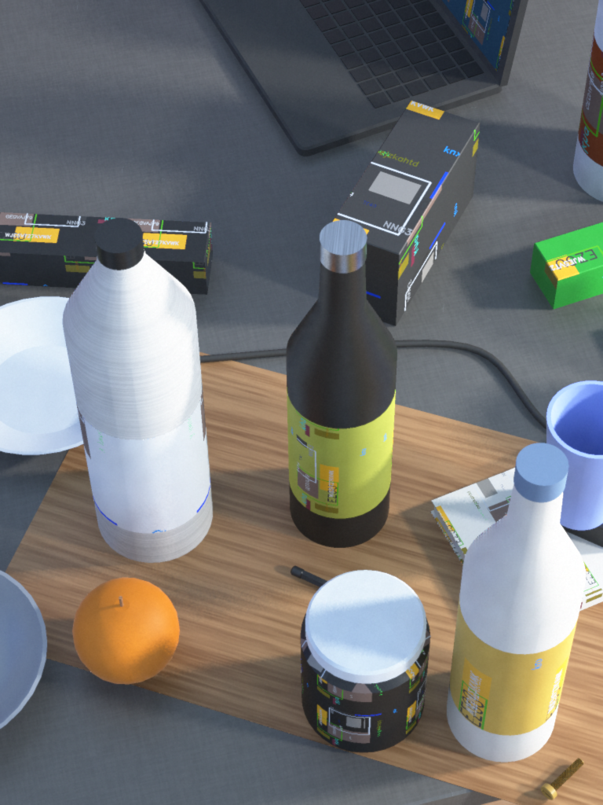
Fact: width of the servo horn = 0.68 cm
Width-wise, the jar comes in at 8 cm.
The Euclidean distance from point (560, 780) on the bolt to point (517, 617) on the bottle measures 19 cm.
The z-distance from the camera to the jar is 116 cm.
